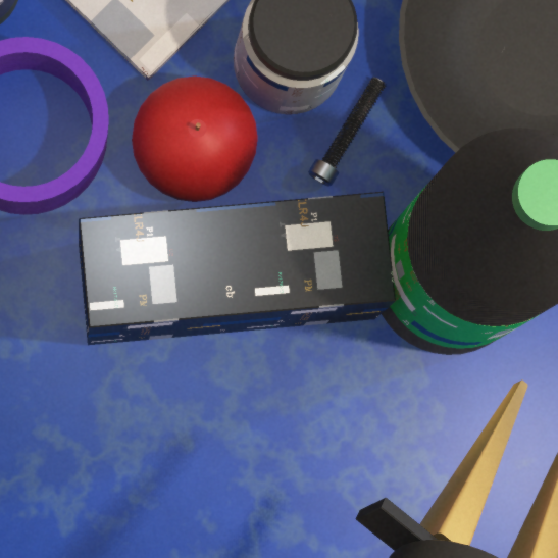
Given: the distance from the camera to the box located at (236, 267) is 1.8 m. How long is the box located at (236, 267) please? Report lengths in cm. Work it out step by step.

Depth ~ 180.0 cm (given)
Opposite edges: (81, 281), (389, 254)
Apparent span = sqrt((389 - 81)**2 + (281 - 254)**2) = 309 px
Focal length ~ 2520 px
Physical span = depth * apparent span / focal length = 180.0 * 309 / 2520 = 22.1 cm
